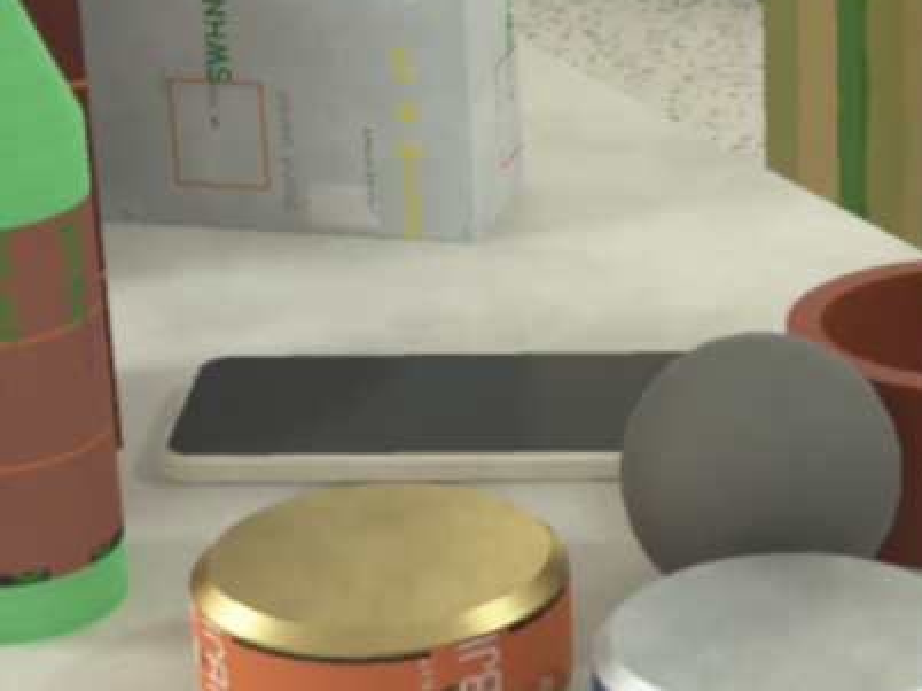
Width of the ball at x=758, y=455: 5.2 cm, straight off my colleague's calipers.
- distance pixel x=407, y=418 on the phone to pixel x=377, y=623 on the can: 14.7 cm
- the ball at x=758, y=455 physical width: 5.2 cm
